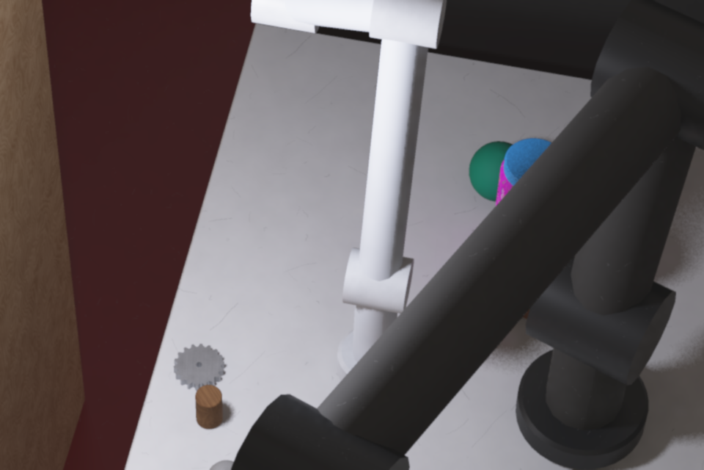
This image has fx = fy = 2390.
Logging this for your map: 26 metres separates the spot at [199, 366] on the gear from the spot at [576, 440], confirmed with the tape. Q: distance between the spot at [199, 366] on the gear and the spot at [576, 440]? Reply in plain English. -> That 26 metres doesn't fit this picture. I'd estimate 0.4 metres.
